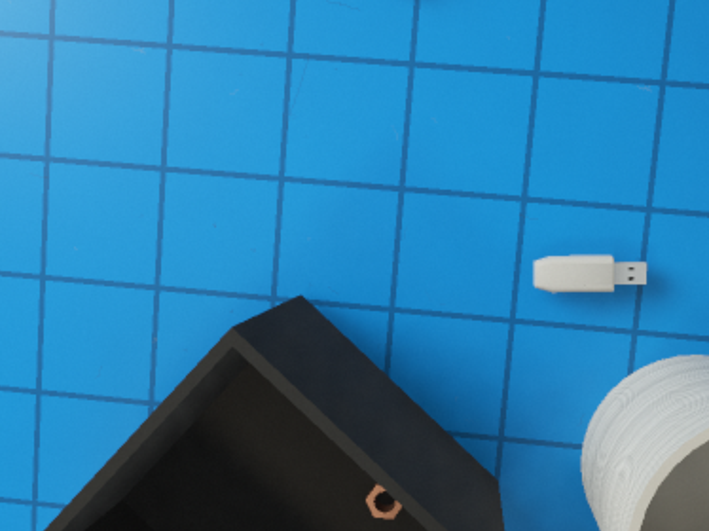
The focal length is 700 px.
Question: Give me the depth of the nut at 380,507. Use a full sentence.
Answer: The camera is separated from the nut at 380,507 by 270 mm.

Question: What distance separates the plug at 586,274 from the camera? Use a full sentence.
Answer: The distance between the lens and the plug at 586,274 is 247 mm.

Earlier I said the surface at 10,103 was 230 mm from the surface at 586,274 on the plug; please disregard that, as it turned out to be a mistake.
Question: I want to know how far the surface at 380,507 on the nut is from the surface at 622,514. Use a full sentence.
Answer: The direct distance between the surface at 380,507 on the nut and the surface at 622,514 works out to 103 mm.

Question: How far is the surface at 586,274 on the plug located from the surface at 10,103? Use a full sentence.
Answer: Measured point to point, the surface at 586,274 on the plug and the surface at 10,103 are 232 mm apart.

